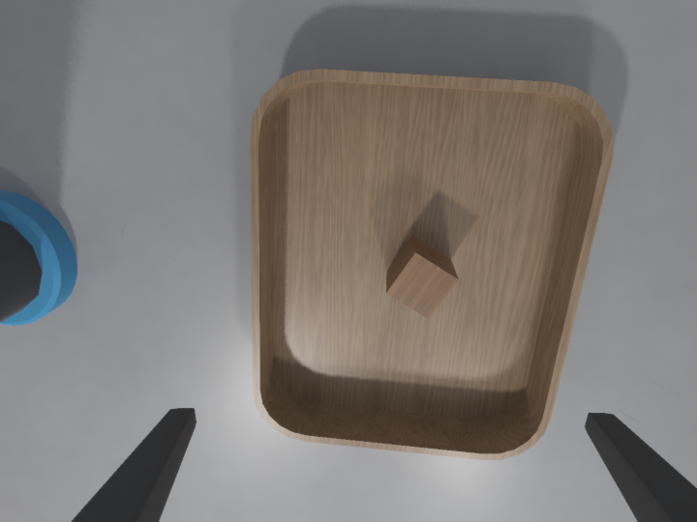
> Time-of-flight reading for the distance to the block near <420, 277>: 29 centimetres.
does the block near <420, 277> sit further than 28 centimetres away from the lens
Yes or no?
Yes
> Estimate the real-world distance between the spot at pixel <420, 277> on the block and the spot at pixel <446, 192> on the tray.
Around 6 centimetres
